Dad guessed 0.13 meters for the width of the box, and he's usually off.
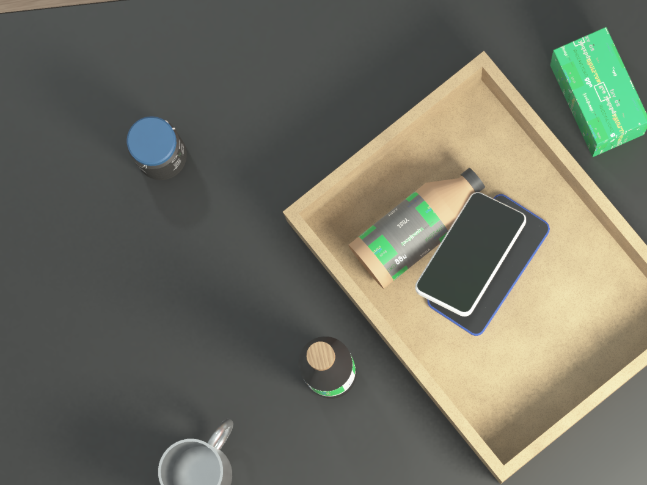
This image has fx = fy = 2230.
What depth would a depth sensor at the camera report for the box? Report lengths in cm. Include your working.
Real size ≈ 8.2 cm
Opposite edges: (568, 106), (629, 78)
Apparent size = √((629 - 568)² + (106 - 78)²) = 67 px
Depth = focal length · real size / apparent size = 2230 · 8.2 / 67 = 272.9 cm
